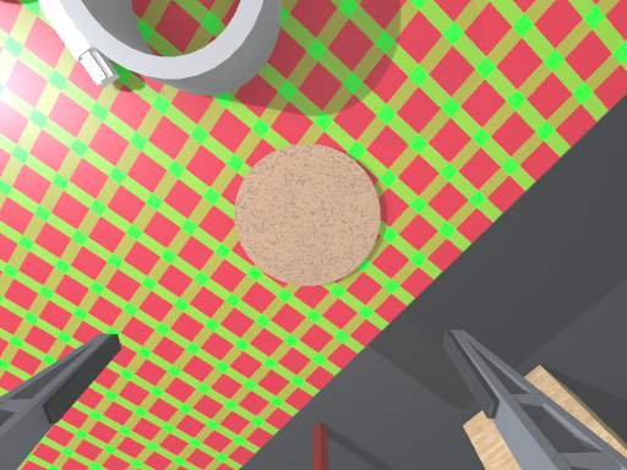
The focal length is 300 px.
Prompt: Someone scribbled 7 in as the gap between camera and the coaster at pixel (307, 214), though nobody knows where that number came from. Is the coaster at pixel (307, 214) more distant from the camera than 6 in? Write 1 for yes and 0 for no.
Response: 1

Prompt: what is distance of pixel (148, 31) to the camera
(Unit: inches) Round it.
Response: 7 in.

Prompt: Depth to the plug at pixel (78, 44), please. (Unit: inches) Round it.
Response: 6 in.

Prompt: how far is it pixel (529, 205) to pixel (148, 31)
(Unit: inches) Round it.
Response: 41 in.

